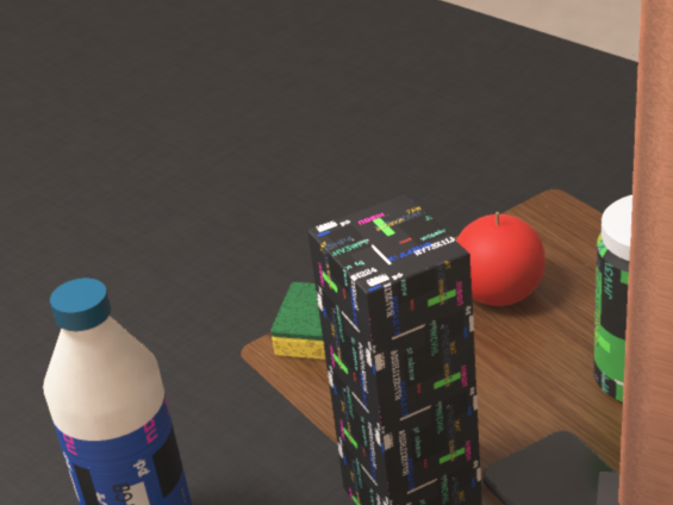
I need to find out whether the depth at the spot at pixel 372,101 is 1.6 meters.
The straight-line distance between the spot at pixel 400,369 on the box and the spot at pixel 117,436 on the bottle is 0.163 meters.
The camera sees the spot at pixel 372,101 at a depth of 1.251 meters.
